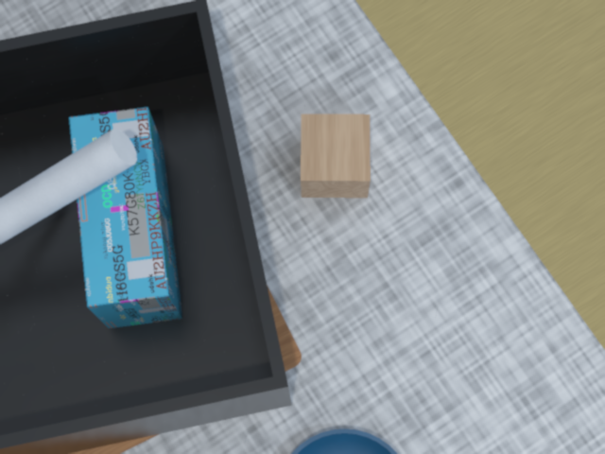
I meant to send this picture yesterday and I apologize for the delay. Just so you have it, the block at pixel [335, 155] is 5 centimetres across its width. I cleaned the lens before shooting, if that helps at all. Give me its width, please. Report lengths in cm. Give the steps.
True span = 5.0 cm (given)
So the width is 5.0 cm.
